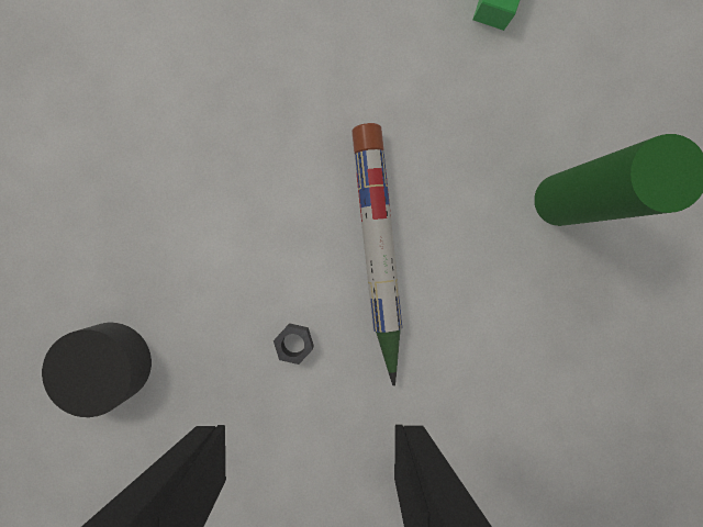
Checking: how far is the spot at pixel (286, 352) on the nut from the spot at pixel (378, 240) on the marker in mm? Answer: around 80 millimeters
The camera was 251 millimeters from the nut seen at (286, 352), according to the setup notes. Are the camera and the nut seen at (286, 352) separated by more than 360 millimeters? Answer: no
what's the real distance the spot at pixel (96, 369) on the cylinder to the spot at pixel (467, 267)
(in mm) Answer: around 226 millimeters
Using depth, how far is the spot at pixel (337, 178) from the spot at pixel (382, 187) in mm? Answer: around 32 millimeters
